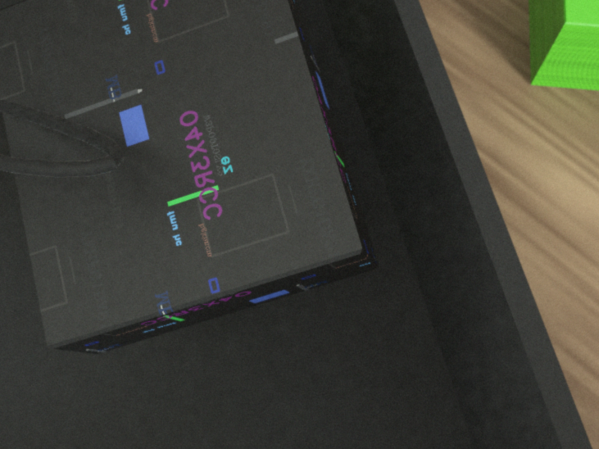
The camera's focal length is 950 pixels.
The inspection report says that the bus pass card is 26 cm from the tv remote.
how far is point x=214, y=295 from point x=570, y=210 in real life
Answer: 14.9 cm
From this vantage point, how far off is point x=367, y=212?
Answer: 30.4 cm
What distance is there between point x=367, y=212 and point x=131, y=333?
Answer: 10.7 cm
